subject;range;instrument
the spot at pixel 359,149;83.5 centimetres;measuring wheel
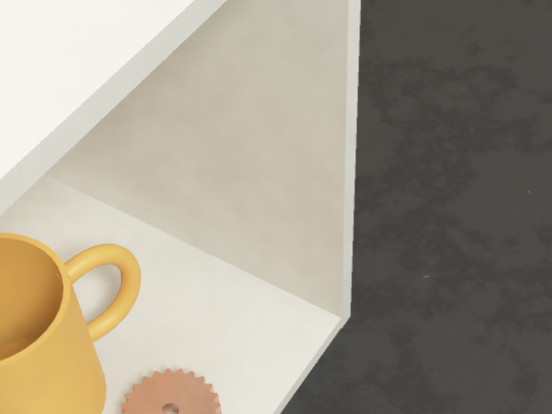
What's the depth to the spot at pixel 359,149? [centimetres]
83.5 centimetres

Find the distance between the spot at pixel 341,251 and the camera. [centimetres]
approximately 64.5 centimetres

